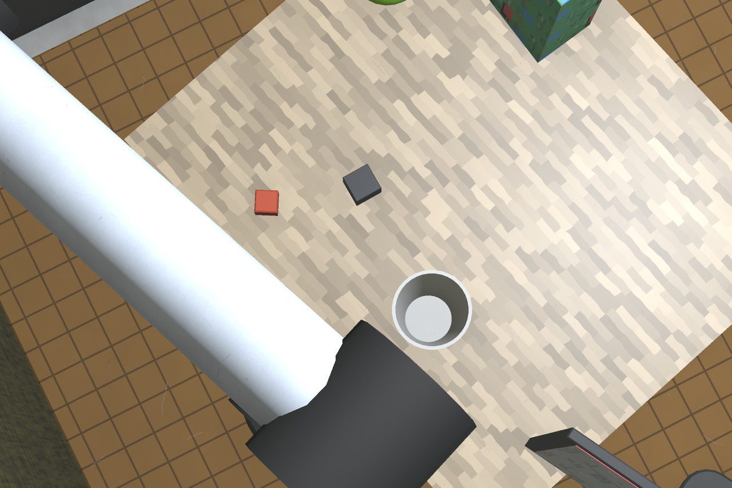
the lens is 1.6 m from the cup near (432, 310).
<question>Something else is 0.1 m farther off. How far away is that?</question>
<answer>1.7 m</answer>
